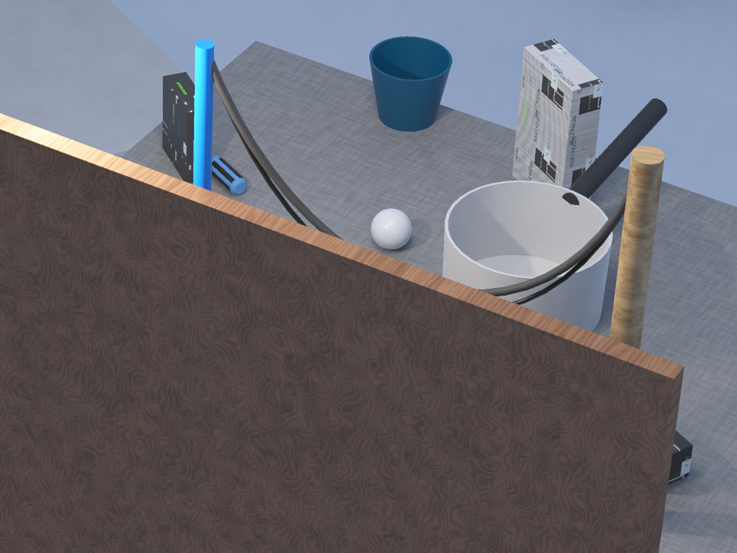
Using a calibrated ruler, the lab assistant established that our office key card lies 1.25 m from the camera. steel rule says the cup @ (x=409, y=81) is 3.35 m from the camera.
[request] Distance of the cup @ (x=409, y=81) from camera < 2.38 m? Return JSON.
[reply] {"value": false}
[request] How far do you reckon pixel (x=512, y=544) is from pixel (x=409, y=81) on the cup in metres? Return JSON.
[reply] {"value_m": 0.86}
